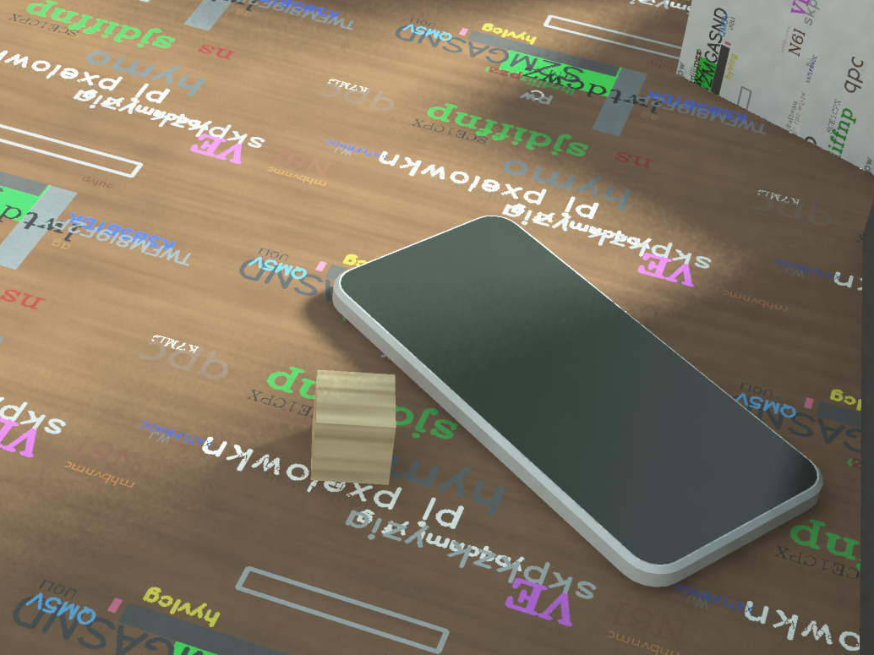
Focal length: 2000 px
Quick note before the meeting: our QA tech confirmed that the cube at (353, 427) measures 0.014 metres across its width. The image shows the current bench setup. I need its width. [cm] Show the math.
Actual span = 1.4 cm, as given
So the width is 1.4 cm.
